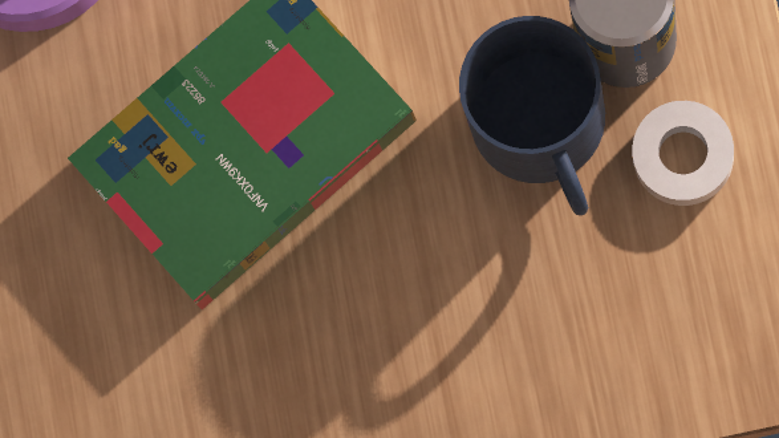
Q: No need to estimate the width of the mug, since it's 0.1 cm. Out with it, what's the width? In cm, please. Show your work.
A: 0.1 cm can't be right, so I'll go by the picture.
Depth ≈ 212.4 cm
Edges: (461, 95), (604, 124)
Span in pixels = √((604 - 461)² + (124 - 95)²) = 146 px
Focal length ≈ 3330 px
Physical span = depth × span in pixels / focal length = 212.4 × 146 / 3330 = 9.3 cm
